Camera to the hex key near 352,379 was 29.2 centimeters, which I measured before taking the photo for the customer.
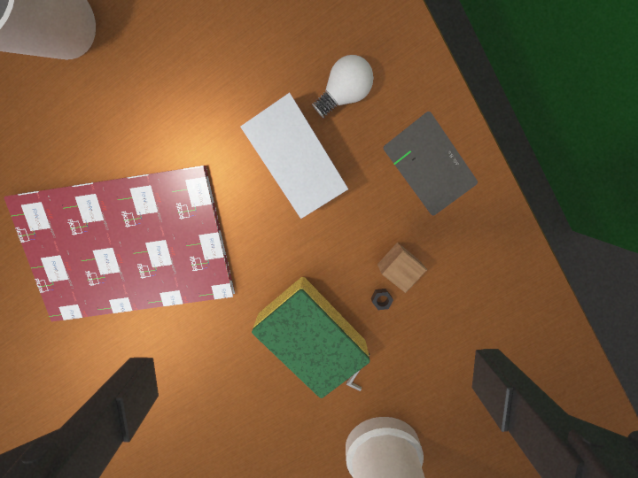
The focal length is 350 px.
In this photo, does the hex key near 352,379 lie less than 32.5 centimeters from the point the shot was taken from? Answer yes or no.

Yes.

